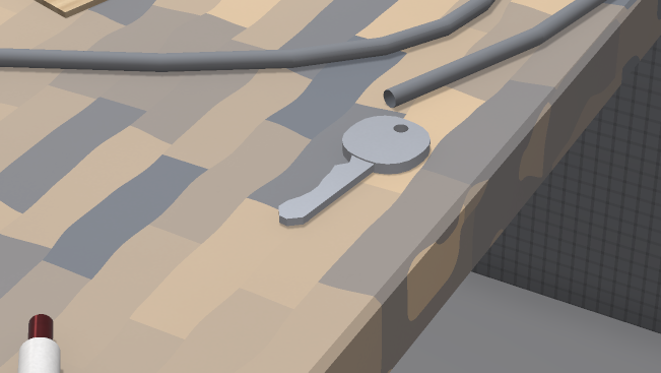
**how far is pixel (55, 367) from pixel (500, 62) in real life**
I'd say 0.175 meters.

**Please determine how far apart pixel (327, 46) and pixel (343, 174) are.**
I get 0.06 meters.

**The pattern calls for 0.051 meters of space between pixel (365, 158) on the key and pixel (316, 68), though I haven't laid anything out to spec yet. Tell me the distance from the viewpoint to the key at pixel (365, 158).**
Its depth is about 0.448 meters.

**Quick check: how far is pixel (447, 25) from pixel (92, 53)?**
About 0.102 meters.

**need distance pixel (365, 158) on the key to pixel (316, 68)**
Around 0.052 meters.

